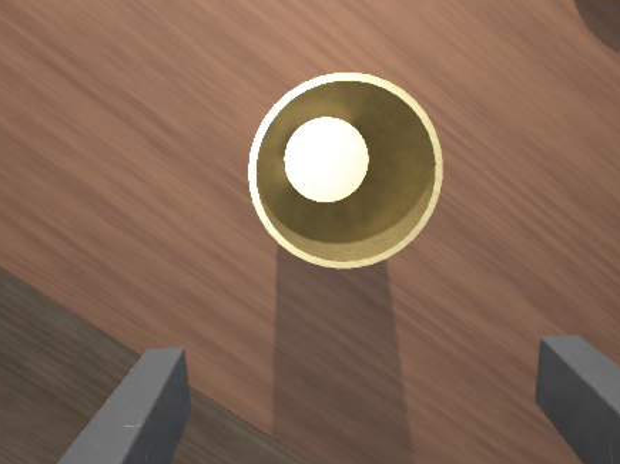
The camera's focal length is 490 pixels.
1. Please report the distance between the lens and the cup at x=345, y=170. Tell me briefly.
30.8 cm.
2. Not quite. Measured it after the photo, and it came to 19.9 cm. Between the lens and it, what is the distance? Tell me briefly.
Depth: 19.9 cm.
